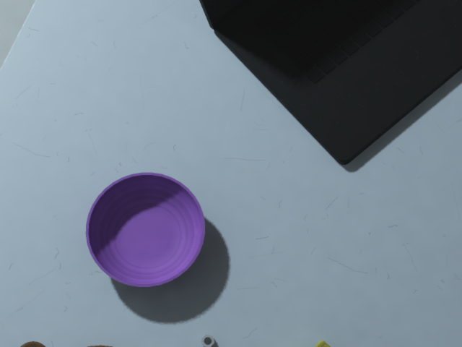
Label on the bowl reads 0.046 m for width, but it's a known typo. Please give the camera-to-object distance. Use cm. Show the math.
Actual span ≈ 13.0 cm
Edge pixels: (86, 229), (204, 229)
Apparent span = 204 - 86 = 118 px
Focal length ≈ 950 px
Distance from the camera = focal length × actual span / apparent span = 950 × 13.0 / 118 = 104.7 cm
